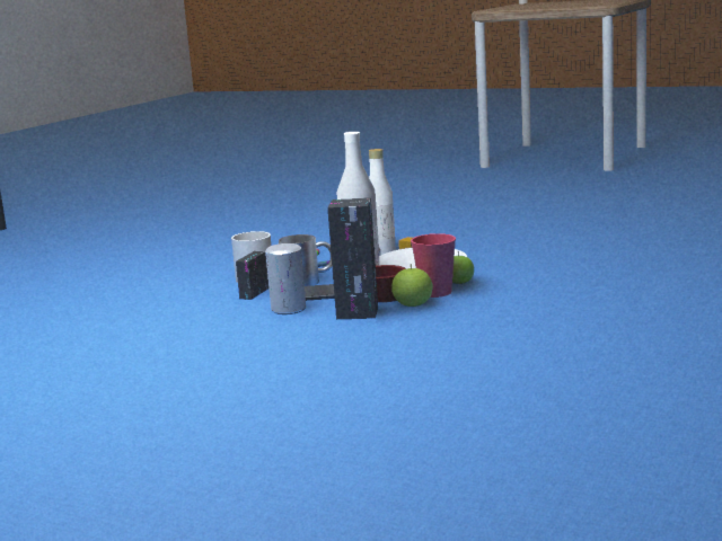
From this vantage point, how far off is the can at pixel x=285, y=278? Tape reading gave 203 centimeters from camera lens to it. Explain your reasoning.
Distance = 203.0 cm (from the question)
So the depth is 203.0 cm.
